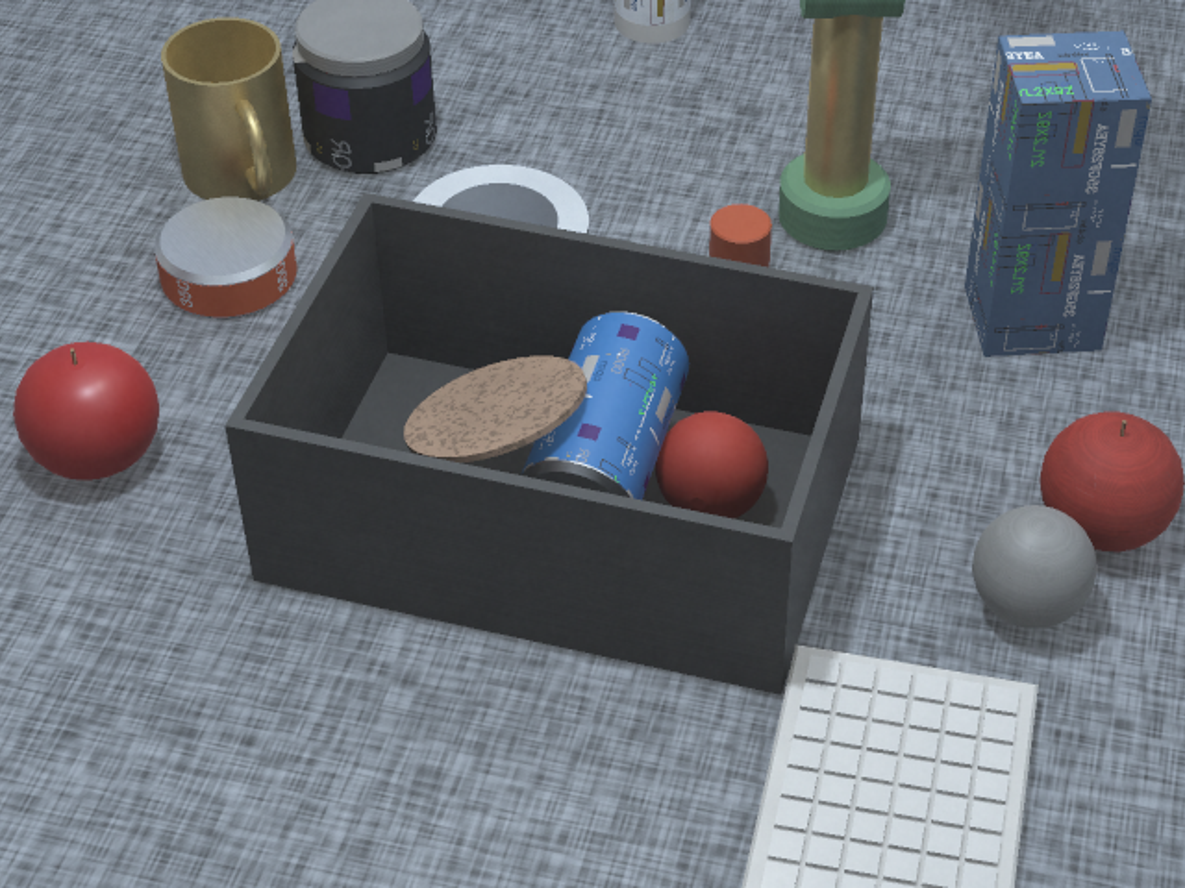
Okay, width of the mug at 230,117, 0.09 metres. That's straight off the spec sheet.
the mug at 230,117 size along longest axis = 0.14 metres
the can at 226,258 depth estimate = 1.7 metres
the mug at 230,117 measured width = 0.09 metres
